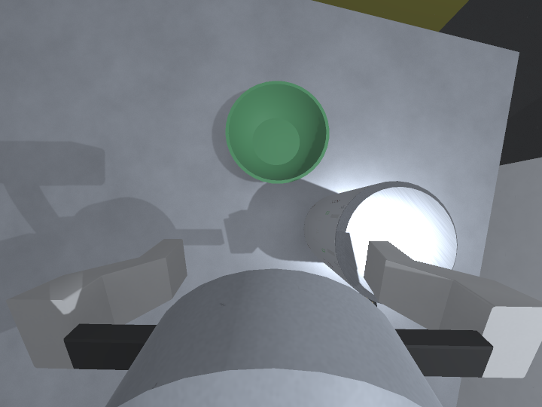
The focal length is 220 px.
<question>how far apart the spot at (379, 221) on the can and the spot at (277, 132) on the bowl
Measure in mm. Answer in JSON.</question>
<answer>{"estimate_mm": 149}</answer>
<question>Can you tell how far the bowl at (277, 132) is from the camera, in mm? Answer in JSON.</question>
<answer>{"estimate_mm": 233}</answer>
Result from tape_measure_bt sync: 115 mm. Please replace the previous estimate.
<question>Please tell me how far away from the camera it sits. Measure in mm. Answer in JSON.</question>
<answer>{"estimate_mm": 115}</answer>
